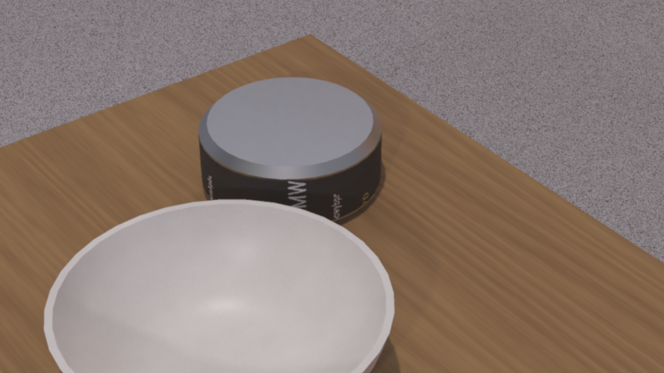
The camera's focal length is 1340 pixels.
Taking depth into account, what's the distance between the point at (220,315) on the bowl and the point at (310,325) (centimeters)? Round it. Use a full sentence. A string stretched from the point at (220,315) on the bowl to the point at (310,325) would measure 4 centimeters.
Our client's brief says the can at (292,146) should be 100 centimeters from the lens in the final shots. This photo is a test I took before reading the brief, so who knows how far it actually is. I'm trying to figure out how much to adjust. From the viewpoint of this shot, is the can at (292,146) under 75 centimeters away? yes
